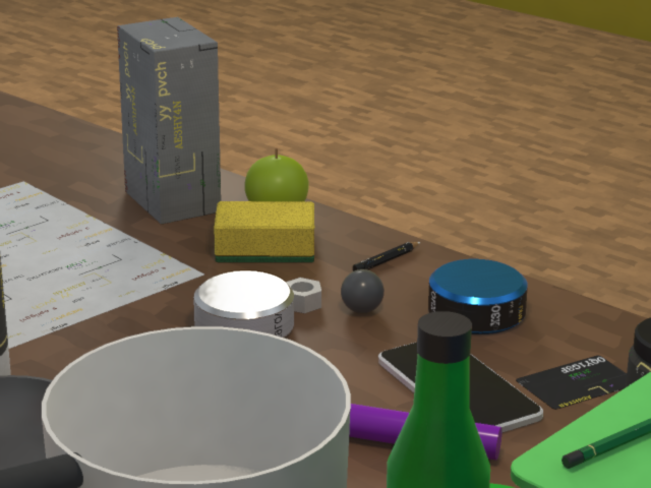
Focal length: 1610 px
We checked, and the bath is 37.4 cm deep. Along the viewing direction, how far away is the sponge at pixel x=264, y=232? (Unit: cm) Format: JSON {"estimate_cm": 148.3}
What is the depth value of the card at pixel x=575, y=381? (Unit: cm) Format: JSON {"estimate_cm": 129.8}
